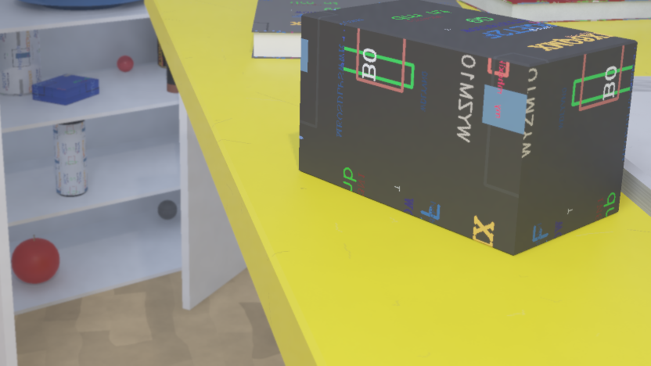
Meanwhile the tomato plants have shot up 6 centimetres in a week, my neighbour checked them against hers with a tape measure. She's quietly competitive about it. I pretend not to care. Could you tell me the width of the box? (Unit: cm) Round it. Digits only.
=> 14
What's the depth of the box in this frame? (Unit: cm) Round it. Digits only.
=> 37
